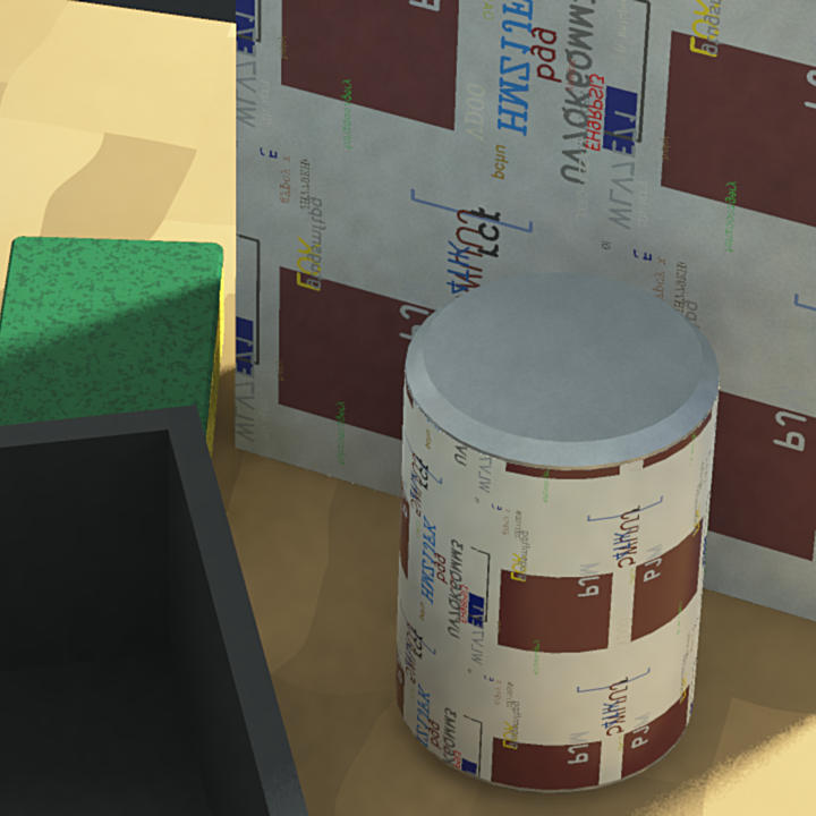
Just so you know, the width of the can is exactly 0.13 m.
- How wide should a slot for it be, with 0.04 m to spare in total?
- 0.17 m
